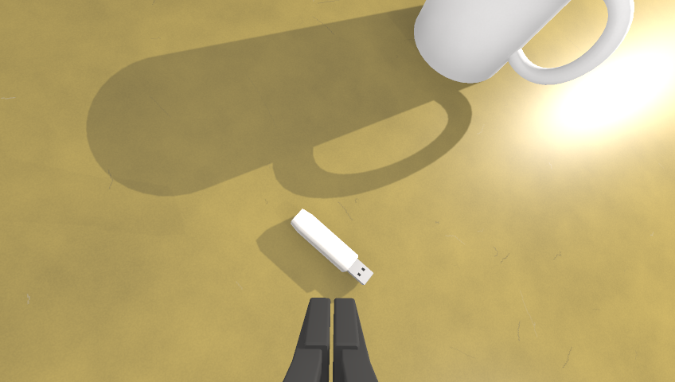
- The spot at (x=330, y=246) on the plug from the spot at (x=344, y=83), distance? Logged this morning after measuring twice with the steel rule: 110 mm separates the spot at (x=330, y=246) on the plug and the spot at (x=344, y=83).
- 110 mm
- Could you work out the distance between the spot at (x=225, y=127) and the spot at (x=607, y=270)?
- 260 mm
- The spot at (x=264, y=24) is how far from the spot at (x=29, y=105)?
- 142 mm
